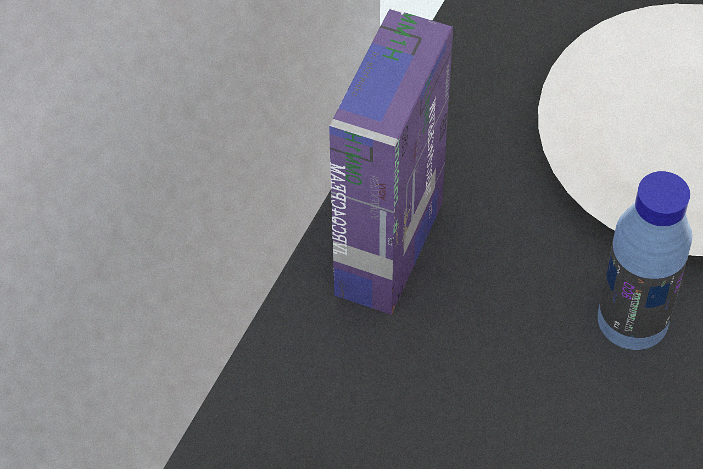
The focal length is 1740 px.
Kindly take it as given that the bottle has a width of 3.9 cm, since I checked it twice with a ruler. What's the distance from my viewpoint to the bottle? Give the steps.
True span = 3.9 cm (your figure)
Opposite edges: (610, 251), (683, 269)
Span in pixels = √((683 - 610)² + (269 - 251)²) = 75 px
Depth = focal length × true span / span in pixels = 1740 × 3.9 / 75 = 90.5 cm
